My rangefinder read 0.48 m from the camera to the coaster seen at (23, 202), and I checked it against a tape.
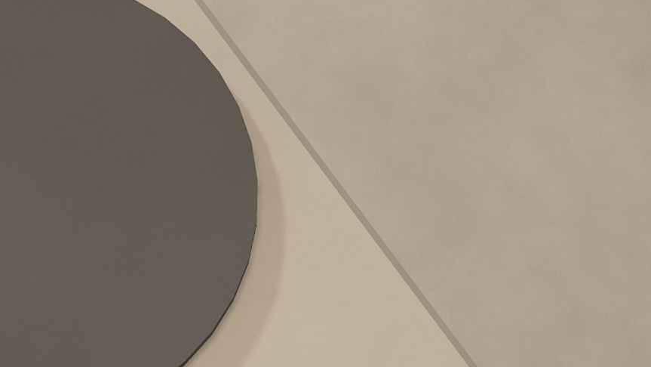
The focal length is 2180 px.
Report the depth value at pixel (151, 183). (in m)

0.48

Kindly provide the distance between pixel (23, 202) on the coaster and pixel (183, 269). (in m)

0.04

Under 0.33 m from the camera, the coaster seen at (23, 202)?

no

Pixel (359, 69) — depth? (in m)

1.15

